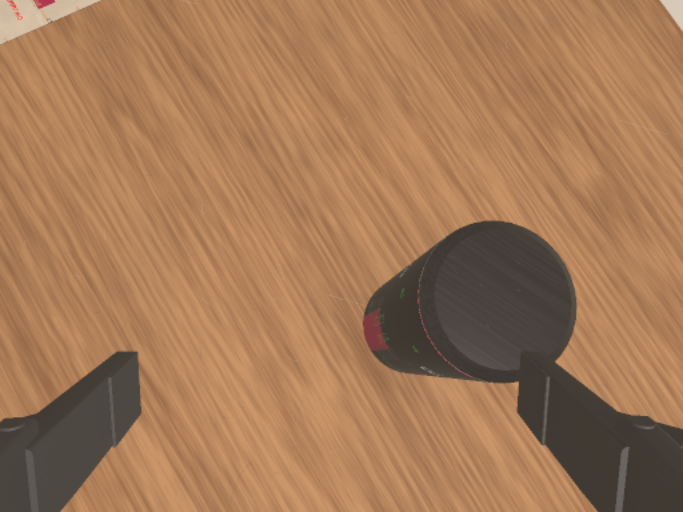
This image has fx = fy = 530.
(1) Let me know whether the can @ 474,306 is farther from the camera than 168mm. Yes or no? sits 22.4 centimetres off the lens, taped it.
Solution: Yes
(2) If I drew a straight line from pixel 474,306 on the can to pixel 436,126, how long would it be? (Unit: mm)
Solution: Approx. 246mm
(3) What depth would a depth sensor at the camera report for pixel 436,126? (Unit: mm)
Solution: Approx. 434mm
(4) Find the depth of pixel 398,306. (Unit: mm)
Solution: Approx. 269mm
